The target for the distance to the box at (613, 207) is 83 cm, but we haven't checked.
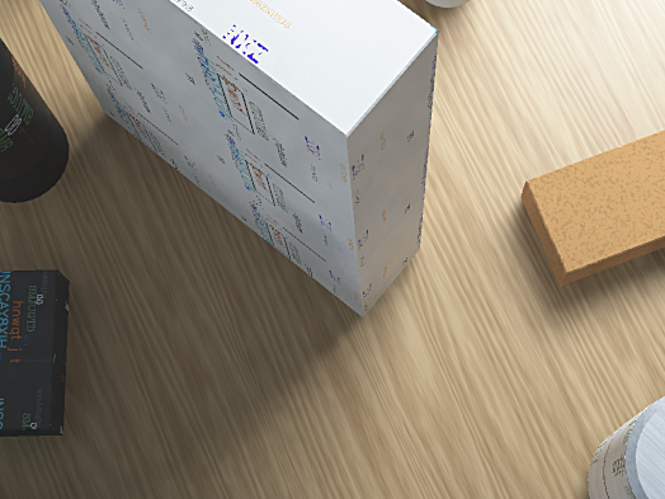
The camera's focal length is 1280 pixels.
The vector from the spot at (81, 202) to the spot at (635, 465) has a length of 35 cm.
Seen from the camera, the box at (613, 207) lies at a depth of 70 cm.
